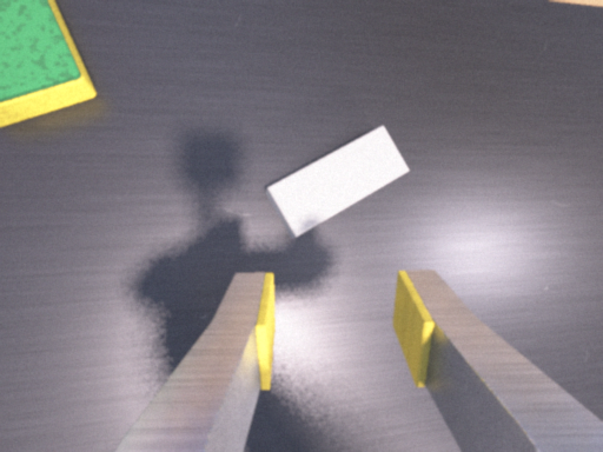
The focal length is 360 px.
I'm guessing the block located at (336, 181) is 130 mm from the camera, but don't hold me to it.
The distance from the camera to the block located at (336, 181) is 247 mm.
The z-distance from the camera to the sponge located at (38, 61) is 207 mm.
